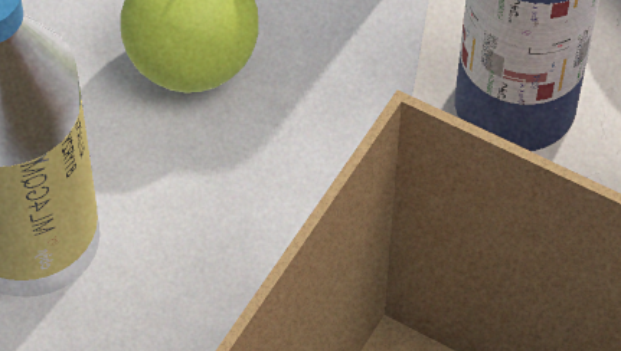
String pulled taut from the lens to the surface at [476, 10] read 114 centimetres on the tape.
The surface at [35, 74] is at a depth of 102 centimetres.
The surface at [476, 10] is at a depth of 114 centimetres.
